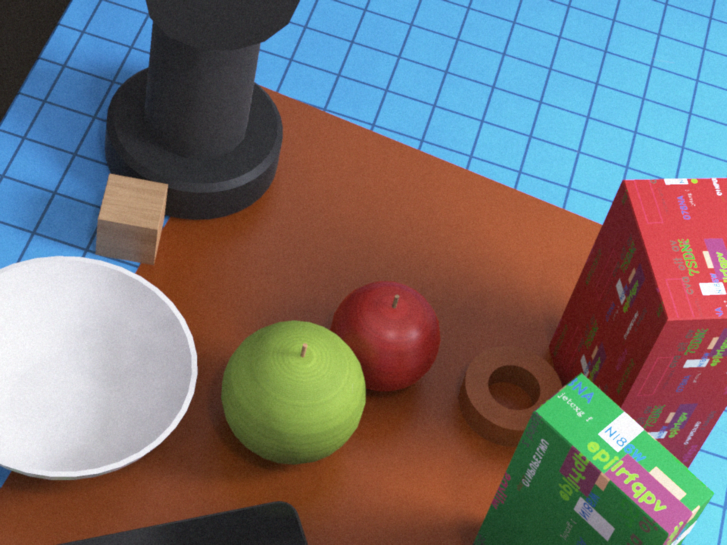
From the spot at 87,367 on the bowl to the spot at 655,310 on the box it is 33 centimeters.
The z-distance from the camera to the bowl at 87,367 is 100 centimeters.
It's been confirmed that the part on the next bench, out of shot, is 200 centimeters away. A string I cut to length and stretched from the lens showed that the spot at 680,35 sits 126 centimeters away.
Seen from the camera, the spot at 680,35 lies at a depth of 126 centimeters.
